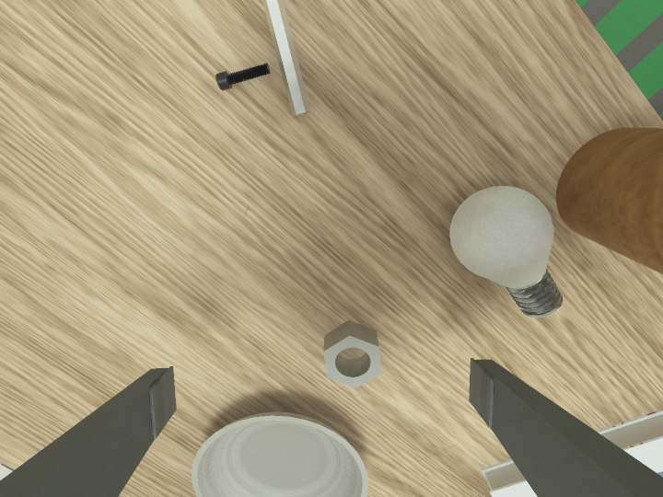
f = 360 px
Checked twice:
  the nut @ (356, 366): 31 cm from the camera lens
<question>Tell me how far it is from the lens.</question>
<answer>31 cm</answer>
